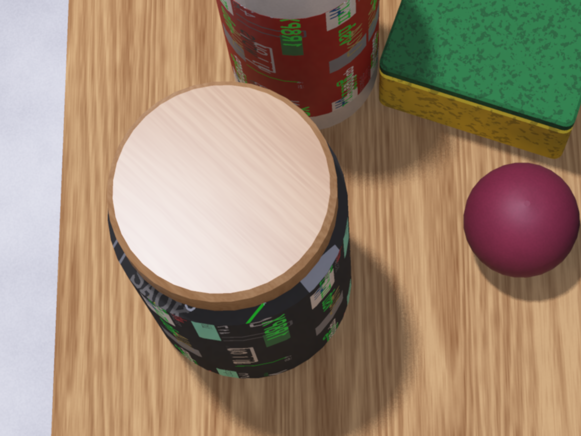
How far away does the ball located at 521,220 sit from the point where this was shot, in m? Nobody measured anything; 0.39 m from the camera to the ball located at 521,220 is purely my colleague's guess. Roughly 0.49 m
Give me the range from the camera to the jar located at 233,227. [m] Roughly 0.42 m
